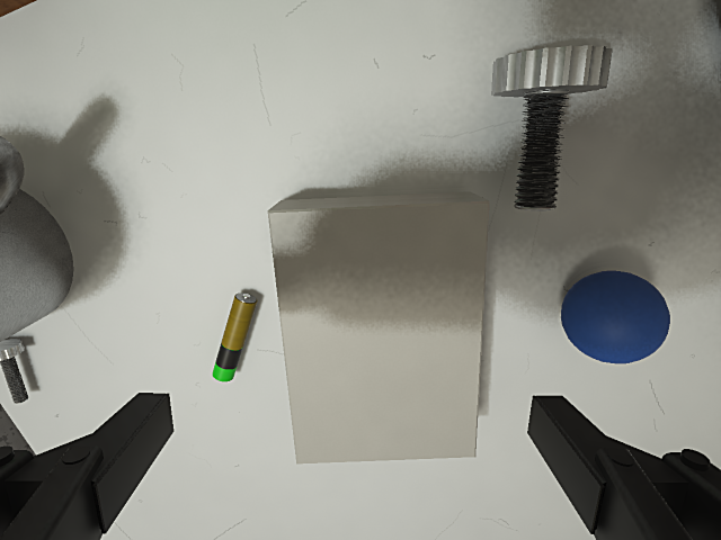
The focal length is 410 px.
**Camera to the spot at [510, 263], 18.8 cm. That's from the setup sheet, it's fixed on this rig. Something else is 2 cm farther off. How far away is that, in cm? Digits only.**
20.8

